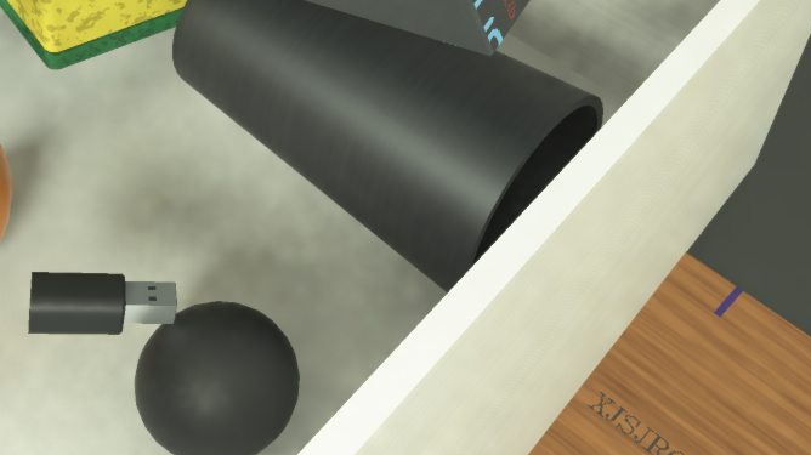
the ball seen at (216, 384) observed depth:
295 mm
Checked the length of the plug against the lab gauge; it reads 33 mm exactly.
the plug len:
33 mm
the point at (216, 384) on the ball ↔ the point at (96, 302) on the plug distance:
34 mm
